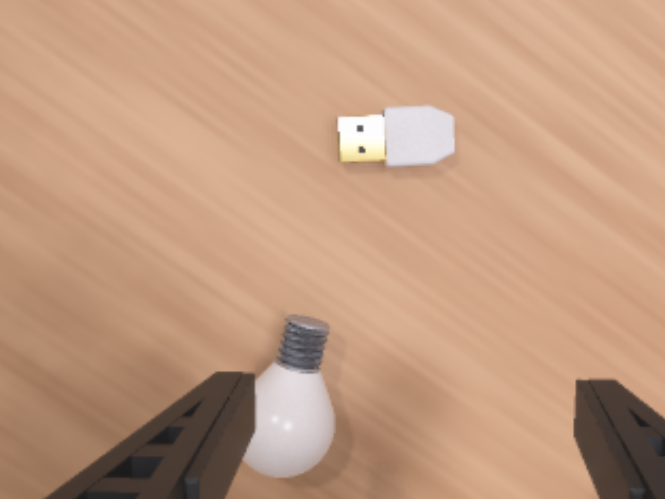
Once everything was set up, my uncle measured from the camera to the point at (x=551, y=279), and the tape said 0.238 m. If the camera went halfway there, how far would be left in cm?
11.9
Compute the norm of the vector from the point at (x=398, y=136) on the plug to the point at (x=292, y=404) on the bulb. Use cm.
7.2
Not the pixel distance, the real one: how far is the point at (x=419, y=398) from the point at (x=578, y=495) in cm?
5.5
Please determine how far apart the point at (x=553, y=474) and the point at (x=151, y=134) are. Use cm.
14.4
